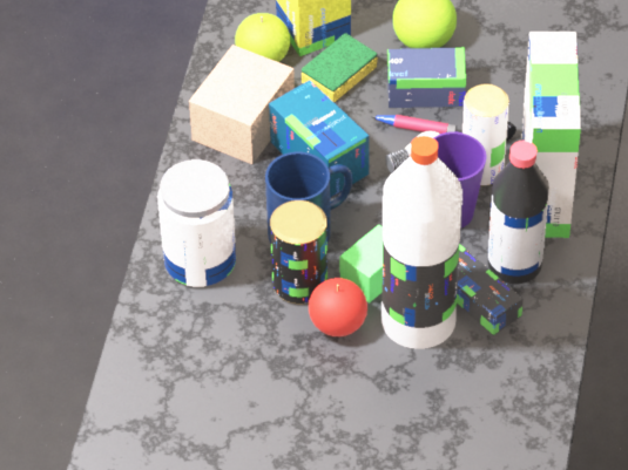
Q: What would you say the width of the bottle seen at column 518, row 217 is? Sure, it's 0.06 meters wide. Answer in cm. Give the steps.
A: Actual size = 6.0 cm (as stated)
No estimate is needed, so the answer is 6.0 cm.
